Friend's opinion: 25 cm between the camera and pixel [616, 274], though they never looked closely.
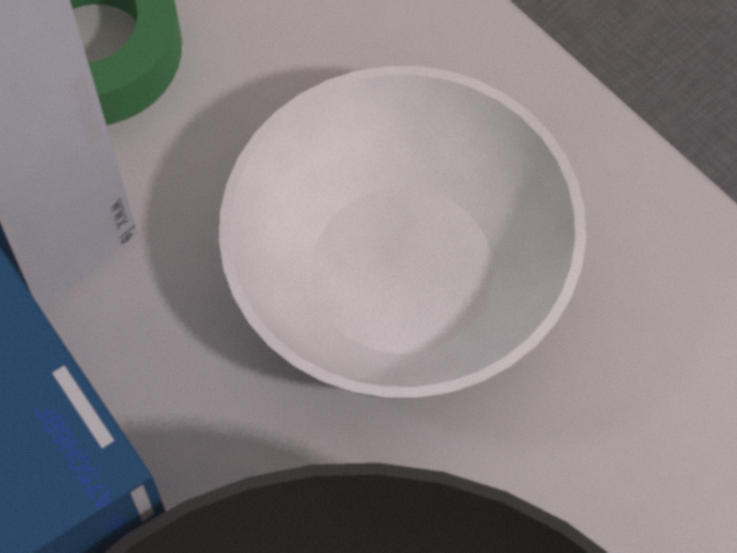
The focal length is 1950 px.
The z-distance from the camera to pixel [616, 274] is 57 cm.
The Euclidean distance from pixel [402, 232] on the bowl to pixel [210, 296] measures 6 cm.
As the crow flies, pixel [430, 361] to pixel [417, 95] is 8 cm.
